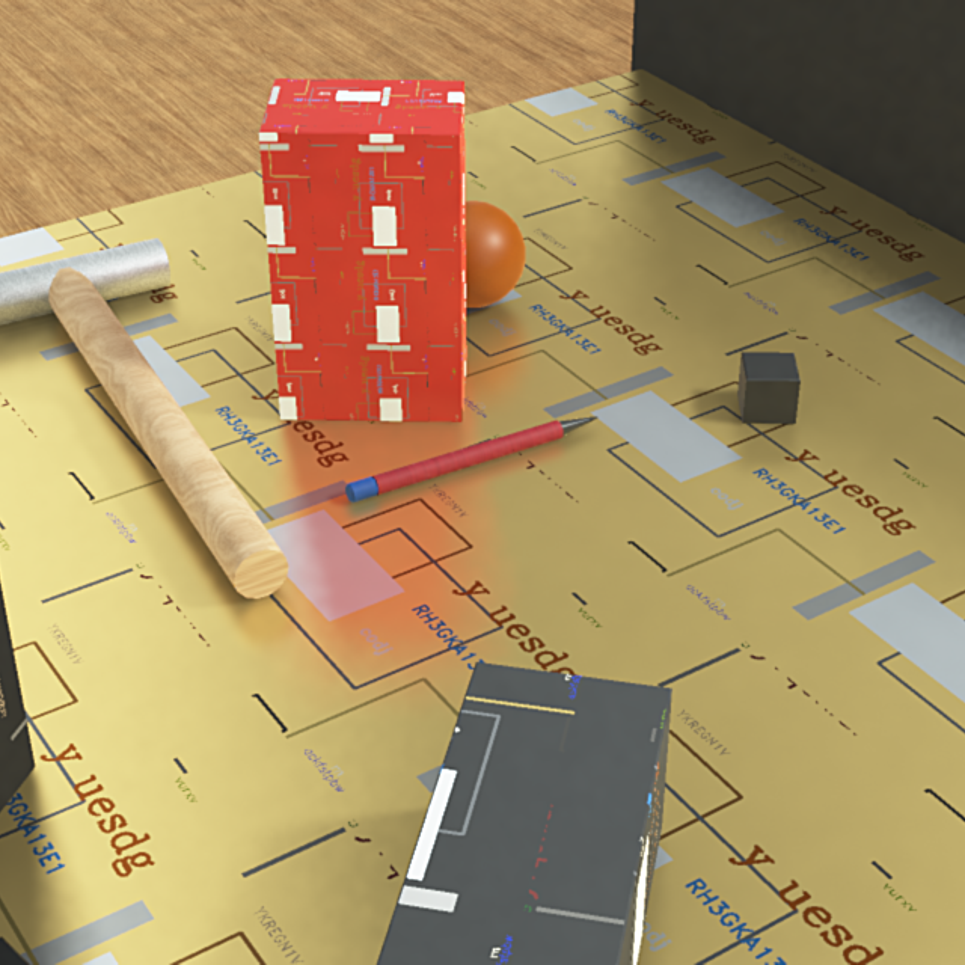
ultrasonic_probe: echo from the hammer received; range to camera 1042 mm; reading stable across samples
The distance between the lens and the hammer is 1042 mm.
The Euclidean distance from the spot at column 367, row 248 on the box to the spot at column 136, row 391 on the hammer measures 156 mm.
